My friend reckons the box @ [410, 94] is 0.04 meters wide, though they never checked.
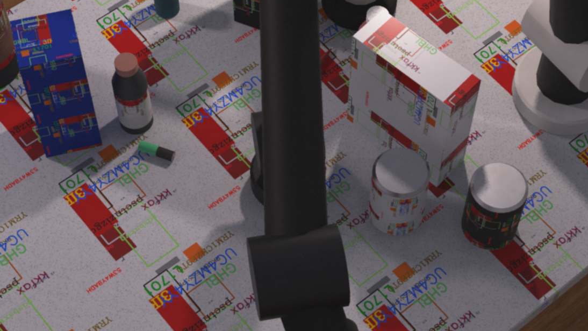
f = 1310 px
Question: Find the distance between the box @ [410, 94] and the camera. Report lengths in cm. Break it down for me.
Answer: True size ~ 19.8 cm
Endpoints: (351, 51), (468, 140)
Size in the image = sqrt((468 - 351)**2 + (140 - 51)**2) = 147 px
Distance = focal length * true size / size in the image = 1310 * 19.8 / 147 = 176.4 cm
